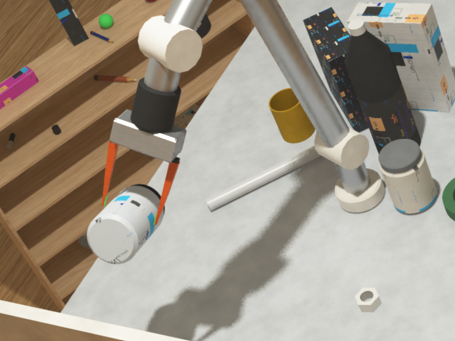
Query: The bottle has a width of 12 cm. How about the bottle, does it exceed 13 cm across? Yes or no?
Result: No
